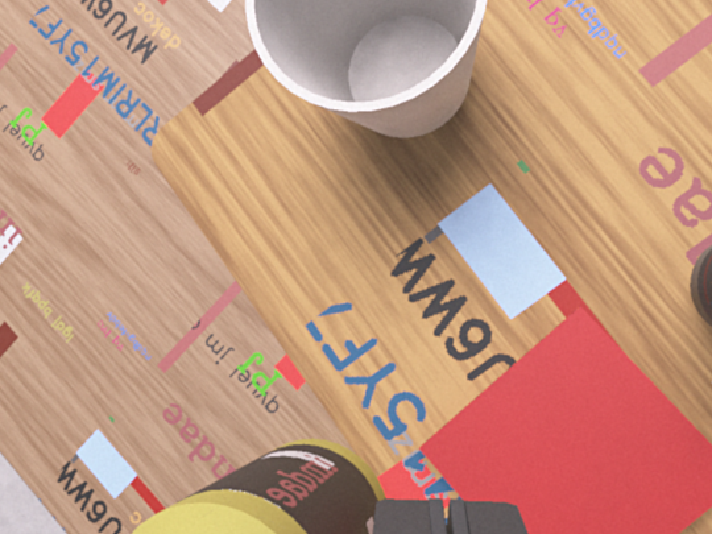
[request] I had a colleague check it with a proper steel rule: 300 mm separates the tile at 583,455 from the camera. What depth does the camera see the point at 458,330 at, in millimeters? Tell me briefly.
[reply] The camera is 320 mm from the point at 458,330.
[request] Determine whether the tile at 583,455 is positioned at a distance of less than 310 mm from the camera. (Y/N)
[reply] Y
